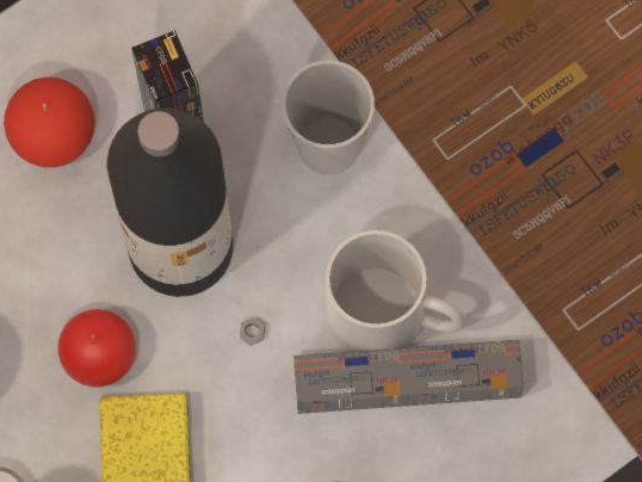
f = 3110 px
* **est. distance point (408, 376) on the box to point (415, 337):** 5cm
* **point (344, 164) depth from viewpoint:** 258cm
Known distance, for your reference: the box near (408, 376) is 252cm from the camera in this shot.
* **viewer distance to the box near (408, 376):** 252cm
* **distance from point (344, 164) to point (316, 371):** 18cm
